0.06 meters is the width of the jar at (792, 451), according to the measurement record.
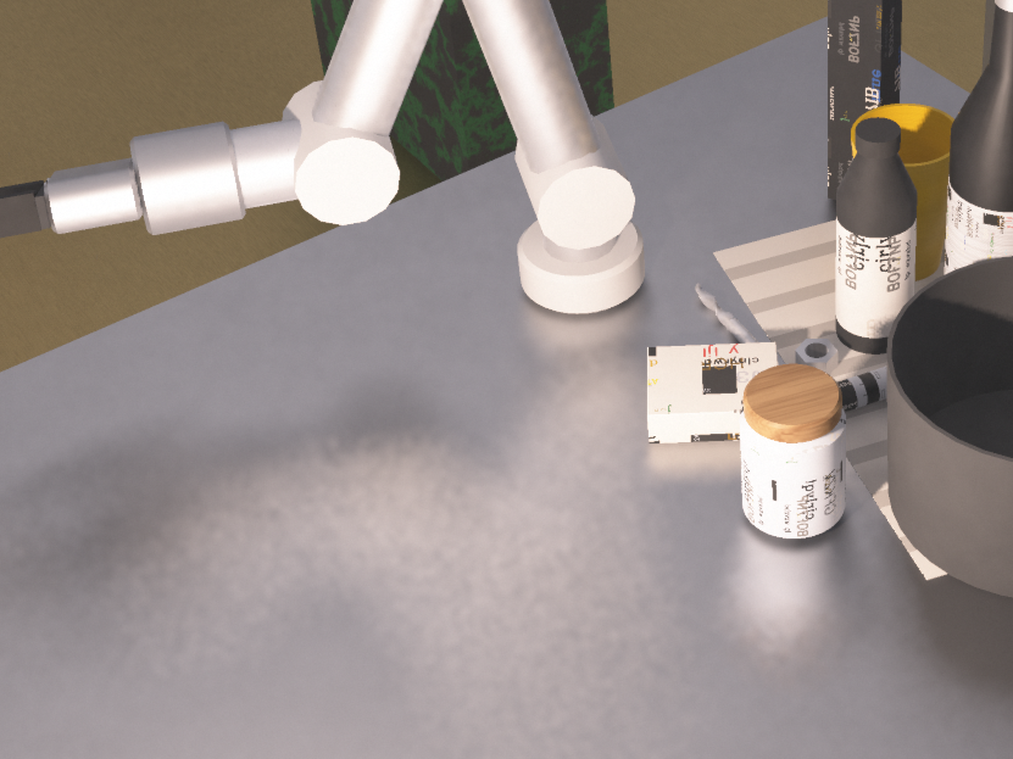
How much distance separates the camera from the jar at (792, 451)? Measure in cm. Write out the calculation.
Real span = 6.0 cm (your figure)
Edge pixels: (741, 451), (845, 451)
Span in the image = 845 - 741 = 104 px
Focal length: about 2060 px
Depth = focal length * real span / span in the image = 2060 * 6.0 / 104 = 118.8 cm
